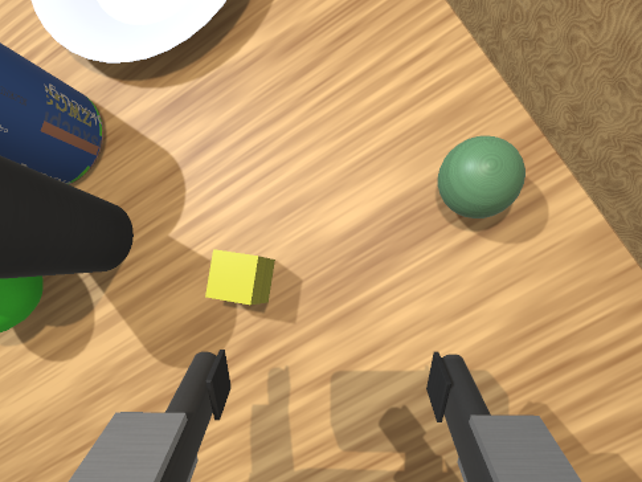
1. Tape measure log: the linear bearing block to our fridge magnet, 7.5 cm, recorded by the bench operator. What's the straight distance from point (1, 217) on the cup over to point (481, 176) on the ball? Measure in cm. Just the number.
22
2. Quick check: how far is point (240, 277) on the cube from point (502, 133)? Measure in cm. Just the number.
17.7
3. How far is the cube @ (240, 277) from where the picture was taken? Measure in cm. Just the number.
19.1
